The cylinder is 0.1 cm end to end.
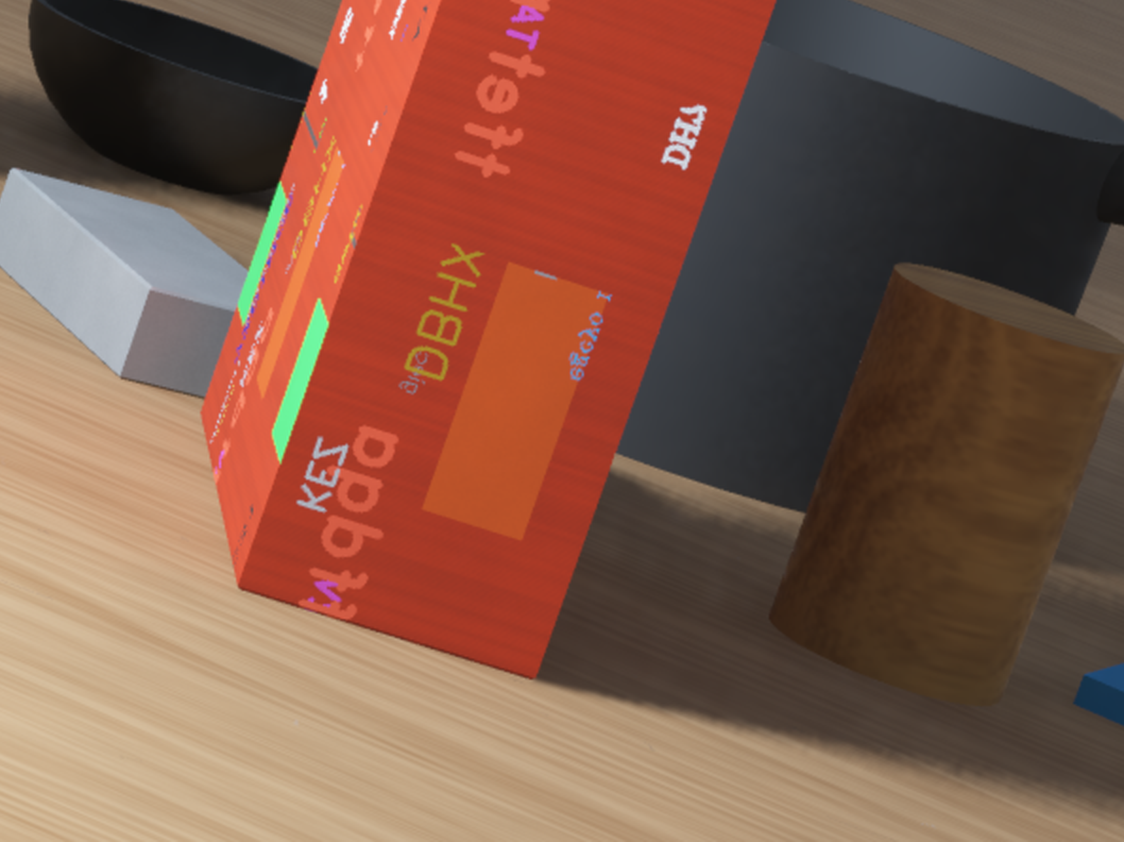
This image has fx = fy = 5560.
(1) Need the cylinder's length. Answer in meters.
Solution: About 0.1 m, going by the photo. Is 0.1 cm a typo?
